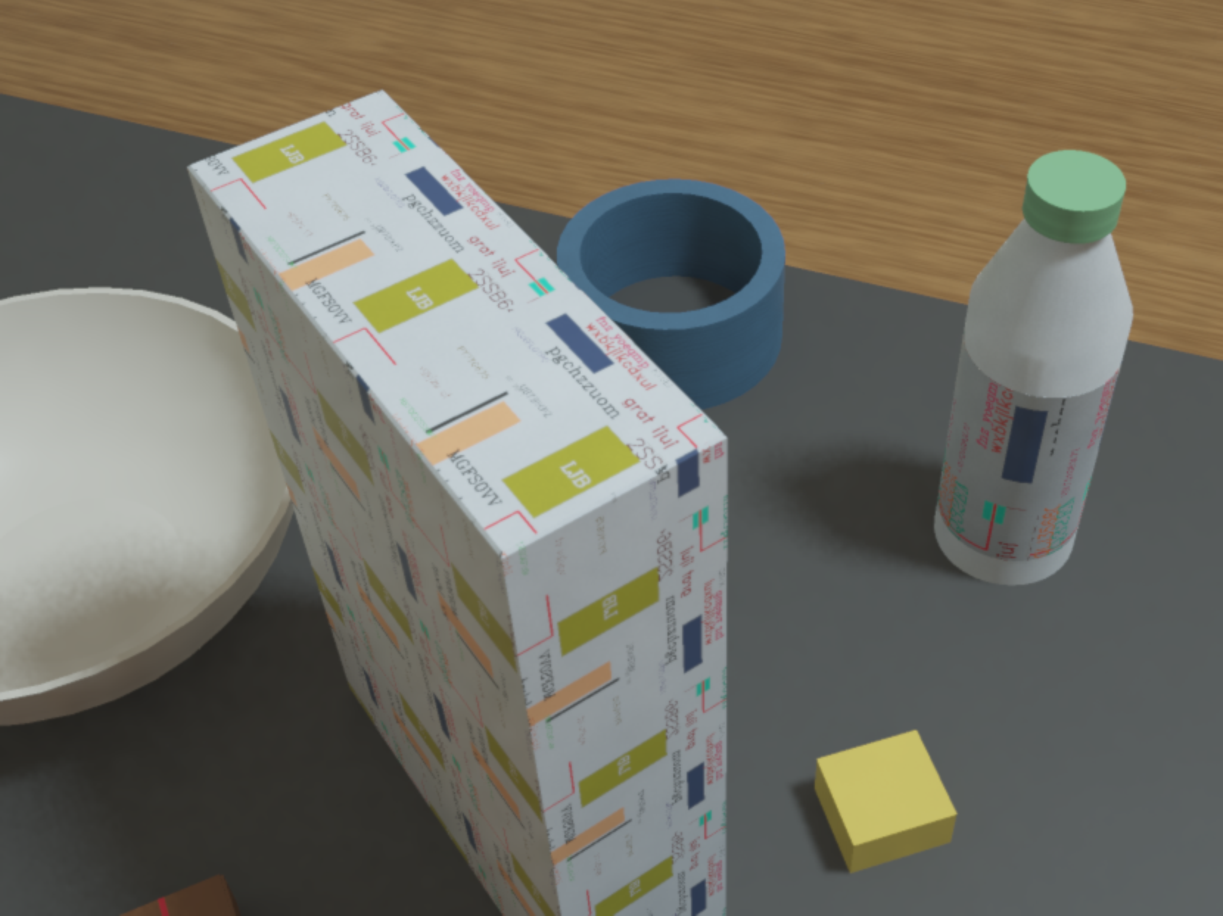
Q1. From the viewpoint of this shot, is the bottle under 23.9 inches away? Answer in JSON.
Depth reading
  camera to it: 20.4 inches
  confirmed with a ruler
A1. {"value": true}

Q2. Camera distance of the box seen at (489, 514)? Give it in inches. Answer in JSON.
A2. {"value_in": 12.5}

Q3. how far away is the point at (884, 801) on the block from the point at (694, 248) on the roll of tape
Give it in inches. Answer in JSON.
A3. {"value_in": 11.2}

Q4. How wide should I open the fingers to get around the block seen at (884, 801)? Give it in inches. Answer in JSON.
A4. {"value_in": 1.5}

